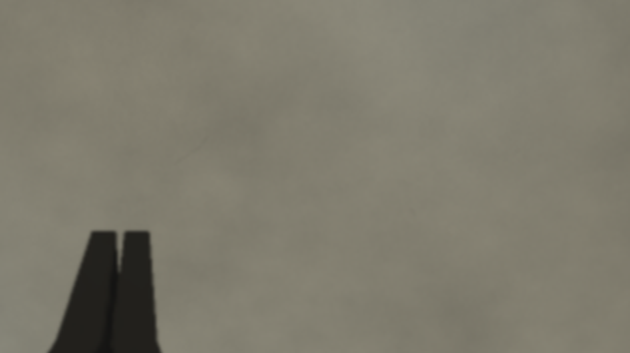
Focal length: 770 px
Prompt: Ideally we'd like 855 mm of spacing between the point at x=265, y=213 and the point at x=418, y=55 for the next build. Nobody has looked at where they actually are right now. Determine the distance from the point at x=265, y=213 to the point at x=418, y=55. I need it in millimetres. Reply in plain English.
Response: Estimated: 65 mm.

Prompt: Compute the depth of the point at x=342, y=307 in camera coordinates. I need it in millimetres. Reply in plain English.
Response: 256 mm, roughly.

